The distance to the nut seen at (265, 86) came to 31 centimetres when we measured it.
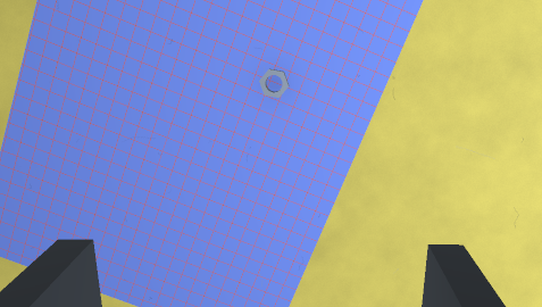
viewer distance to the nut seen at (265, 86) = 31 centimetres
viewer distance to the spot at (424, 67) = 30.9 centimetres
